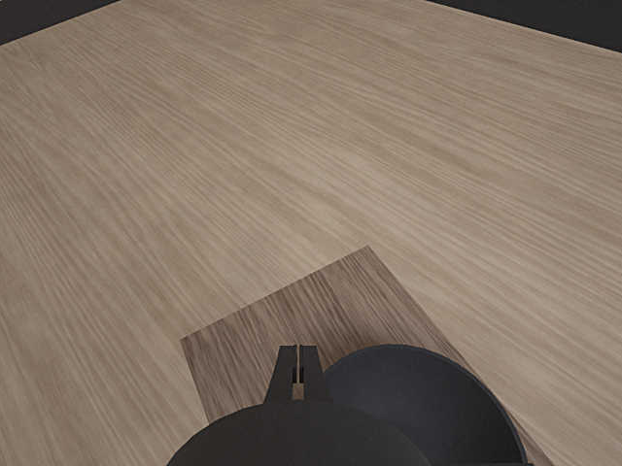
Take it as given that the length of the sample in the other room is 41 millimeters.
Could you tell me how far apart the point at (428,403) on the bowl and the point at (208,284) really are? 222 millimeters
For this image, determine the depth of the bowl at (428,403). 289 millimeters
